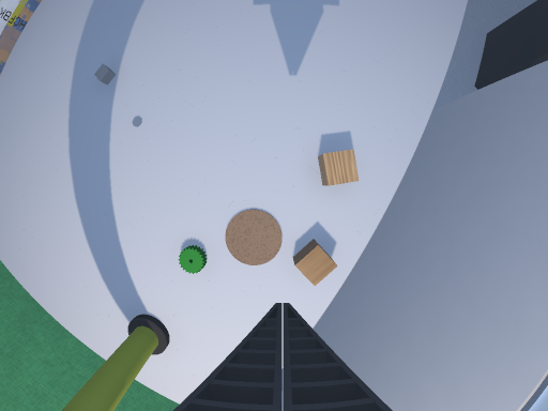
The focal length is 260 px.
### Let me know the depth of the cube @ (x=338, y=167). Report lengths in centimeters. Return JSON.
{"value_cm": 37.6}

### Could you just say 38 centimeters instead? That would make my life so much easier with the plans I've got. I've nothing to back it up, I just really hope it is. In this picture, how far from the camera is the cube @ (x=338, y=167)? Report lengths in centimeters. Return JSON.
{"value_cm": 37.6}

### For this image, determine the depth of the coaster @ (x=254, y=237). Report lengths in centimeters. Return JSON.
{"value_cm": 43}

